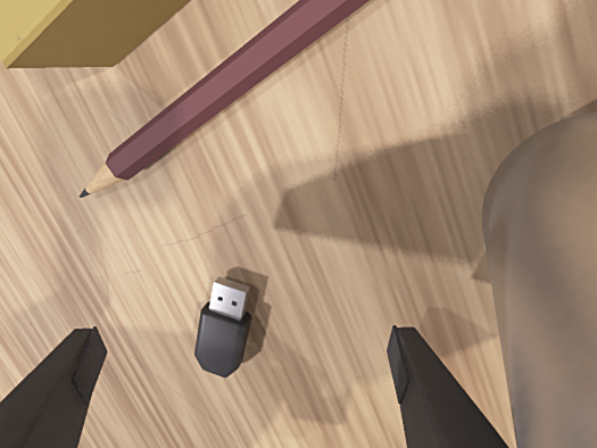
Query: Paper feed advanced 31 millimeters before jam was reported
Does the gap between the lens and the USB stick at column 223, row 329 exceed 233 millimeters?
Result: no
